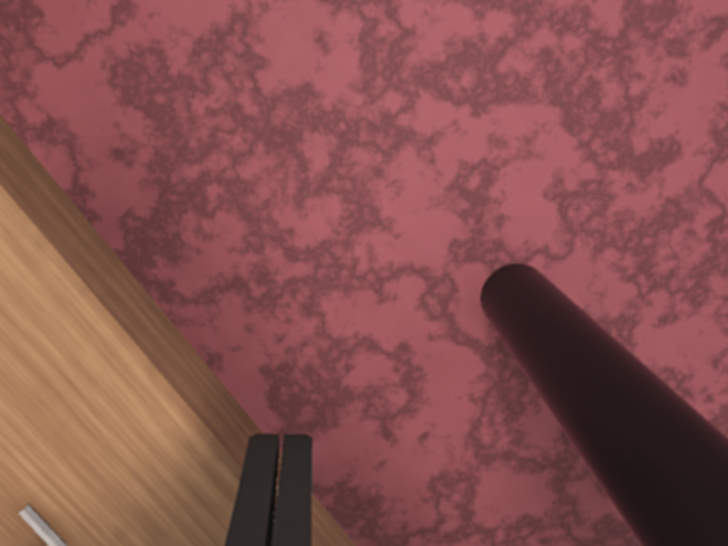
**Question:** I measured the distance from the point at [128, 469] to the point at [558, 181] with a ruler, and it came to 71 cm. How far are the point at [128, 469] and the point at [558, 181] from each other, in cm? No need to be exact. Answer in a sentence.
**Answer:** No need to estimate: it's 71 cm.

